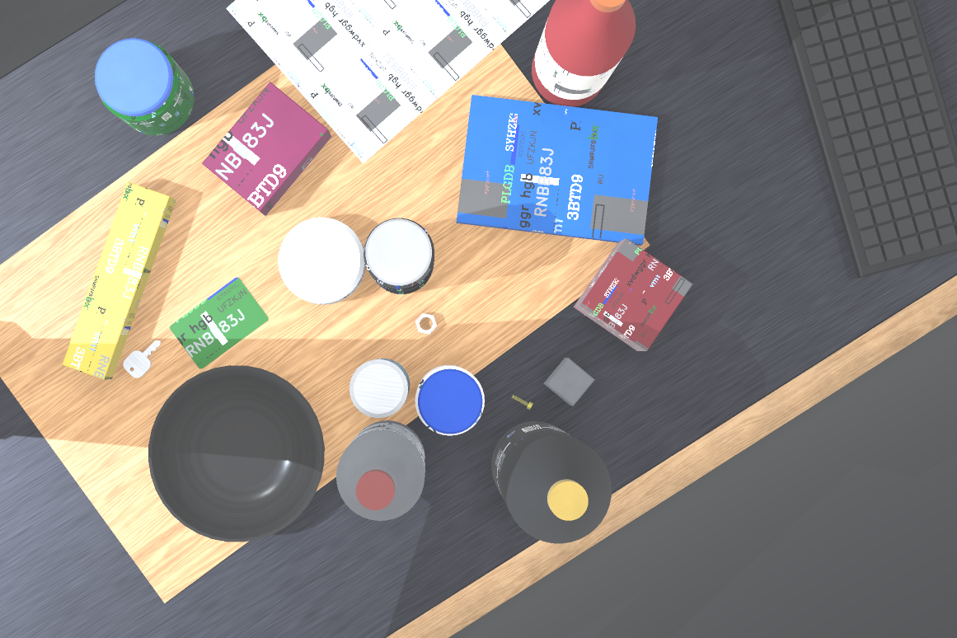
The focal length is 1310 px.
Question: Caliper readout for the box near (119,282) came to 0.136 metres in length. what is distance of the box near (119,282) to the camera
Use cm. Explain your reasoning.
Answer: True size = 13.6 cm (given)
Edge pixels: (86, 372), (151, 190)
Size in the image = √((151 - 86)² + (372 - 190)²) = 193 px
Distance from the camera = focal length × true size / size in the image = 1310 × 13.6 / 193 = 92.3 cm
